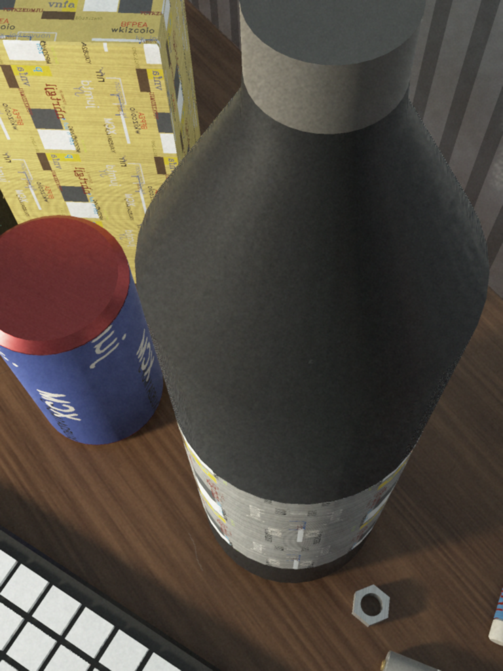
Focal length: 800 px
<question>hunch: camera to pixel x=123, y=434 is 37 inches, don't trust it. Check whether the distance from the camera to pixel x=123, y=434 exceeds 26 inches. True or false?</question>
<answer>False.</answer>
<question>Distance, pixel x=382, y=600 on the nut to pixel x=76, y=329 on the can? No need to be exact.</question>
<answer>~8 inches.</answer>
